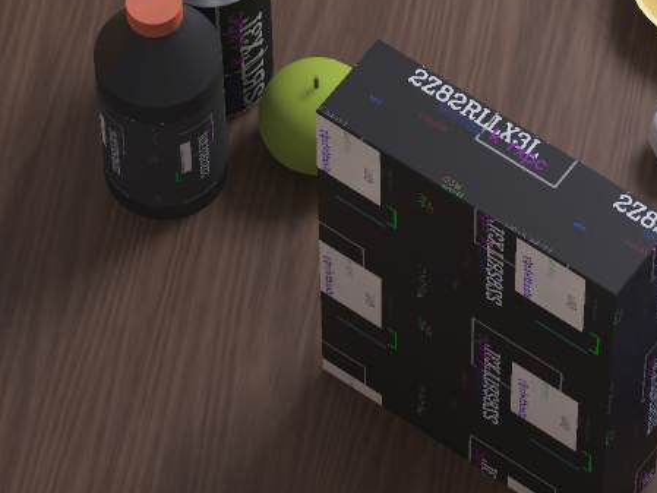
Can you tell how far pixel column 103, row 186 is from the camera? Its depth is about 2.93 m.
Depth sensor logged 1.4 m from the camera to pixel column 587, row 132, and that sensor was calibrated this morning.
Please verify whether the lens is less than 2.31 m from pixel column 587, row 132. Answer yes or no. yes
